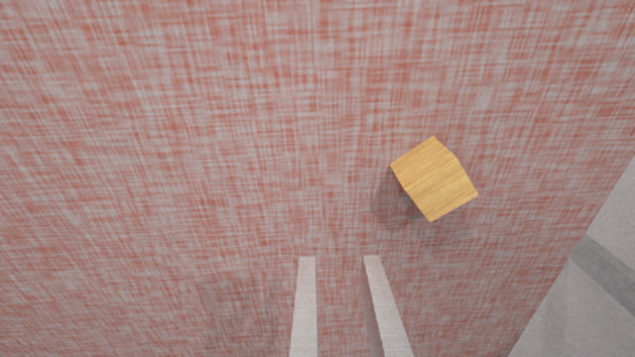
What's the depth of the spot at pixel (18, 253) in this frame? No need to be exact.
Maybe 32 centimetres.
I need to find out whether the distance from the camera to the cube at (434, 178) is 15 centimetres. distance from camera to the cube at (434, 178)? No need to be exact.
It's about 23 centimetres away.
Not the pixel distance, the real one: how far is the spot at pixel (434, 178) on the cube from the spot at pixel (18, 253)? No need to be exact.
~47 centimetres
